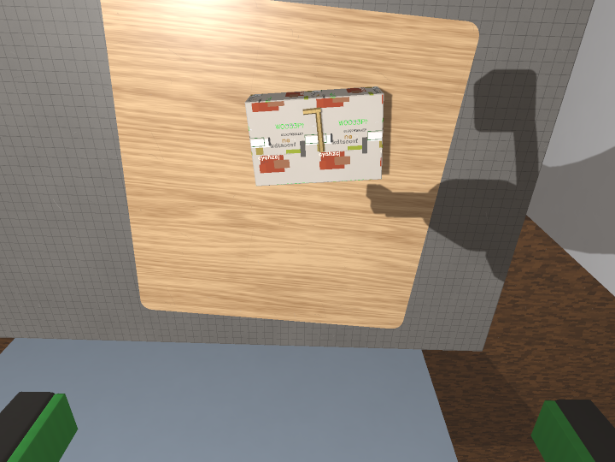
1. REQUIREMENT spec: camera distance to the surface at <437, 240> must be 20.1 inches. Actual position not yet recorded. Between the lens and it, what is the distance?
approximately 17.6 inches
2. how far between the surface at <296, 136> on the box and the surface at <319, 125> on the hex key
approximately 0.9 inches
